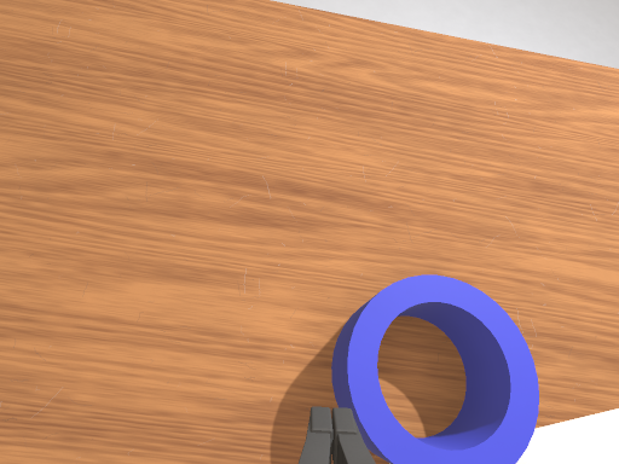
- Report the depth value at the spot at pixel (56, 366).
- Approximately 22.2cm.
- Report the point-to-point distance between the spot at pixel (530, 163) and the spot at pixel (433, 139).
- Approximately 9cm.
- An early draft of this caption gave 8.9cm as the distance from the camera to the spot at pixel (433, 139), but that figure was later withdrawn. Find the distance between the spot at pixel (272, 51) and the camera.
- Approximately 34.3cm.
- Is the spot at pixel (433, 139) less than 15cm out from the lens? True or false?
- False.
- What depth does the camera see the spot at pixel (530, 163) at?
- Approximately 32.8cm.
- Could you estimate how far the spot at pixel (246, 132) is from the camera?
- Approximately 30.4cm.
